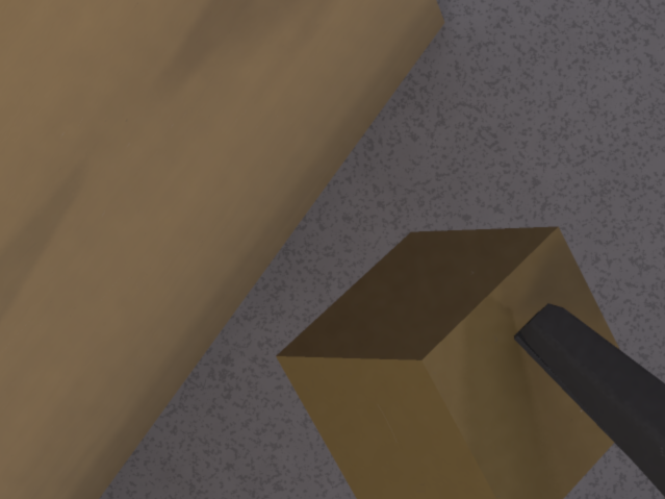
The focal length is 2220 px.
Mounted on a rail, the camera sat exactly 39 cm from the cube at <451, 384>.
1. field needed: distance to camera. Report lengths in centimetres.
39 cm
